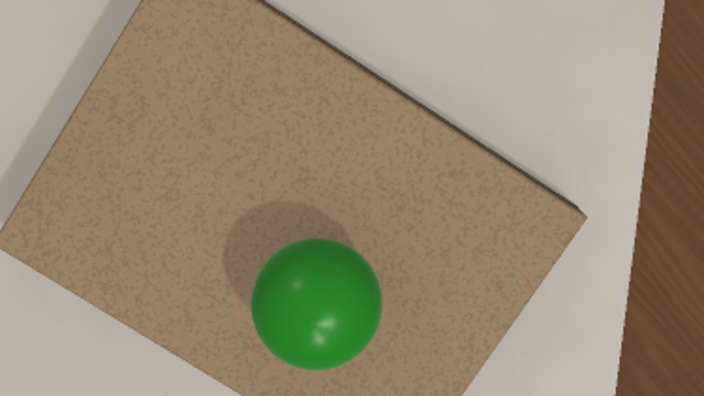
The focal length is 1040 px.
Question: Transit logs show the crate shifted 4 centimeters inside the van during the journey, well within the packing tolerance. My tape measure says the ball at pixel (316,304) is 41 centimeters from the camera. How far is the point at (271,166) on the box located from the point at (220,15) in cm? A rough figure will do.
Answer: 7

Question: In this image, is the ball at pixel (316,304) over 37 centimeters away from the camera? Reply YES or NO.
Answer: YES

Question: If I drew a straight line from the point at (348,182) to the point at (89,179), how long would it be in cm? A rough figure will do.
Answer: 11

